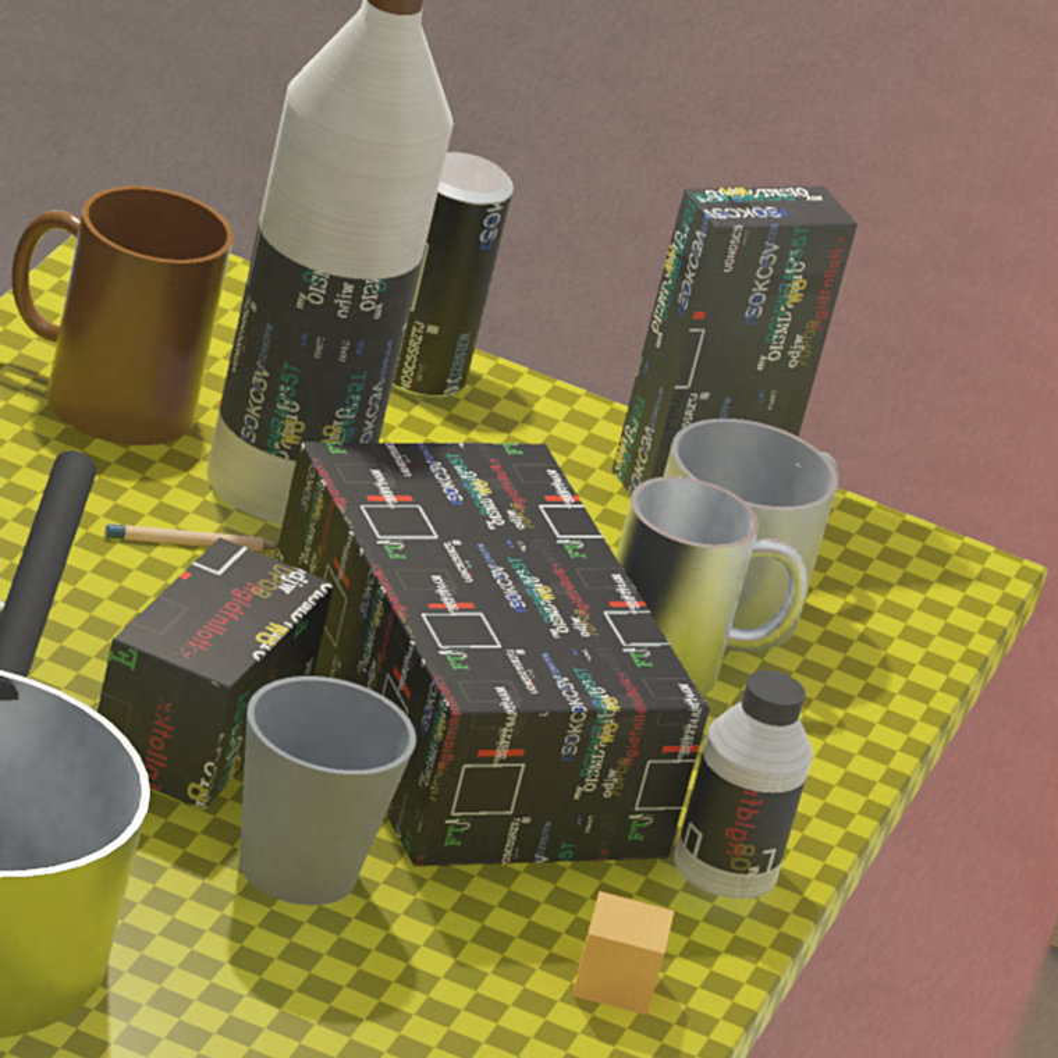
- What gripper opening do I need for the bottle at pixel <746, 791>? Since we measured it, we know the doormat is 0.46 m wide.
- 0.05 m
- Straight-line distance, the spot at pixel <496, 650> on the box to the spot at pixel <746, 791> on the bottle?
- 0.14 m
